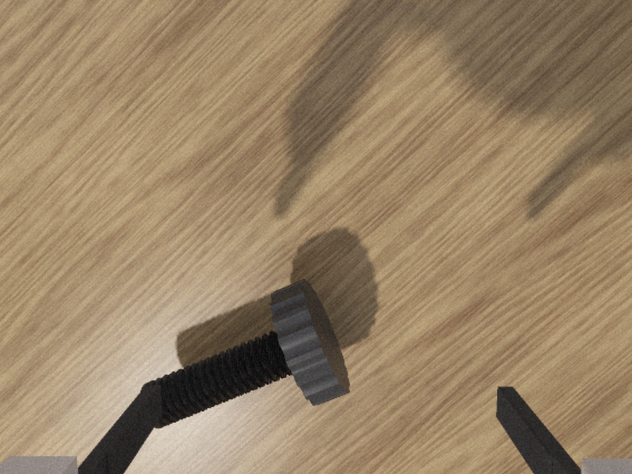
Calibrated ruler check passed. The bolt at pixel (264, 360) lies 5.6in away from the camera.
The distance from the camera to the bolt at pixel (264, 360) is 5.6in.
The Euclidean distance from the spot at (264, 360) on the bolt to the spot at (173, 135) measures 2.9in.
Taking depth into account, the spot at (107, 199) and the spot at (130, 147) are 0.7in apart.
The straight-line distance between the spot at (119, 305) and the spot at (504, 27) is 5.7in.
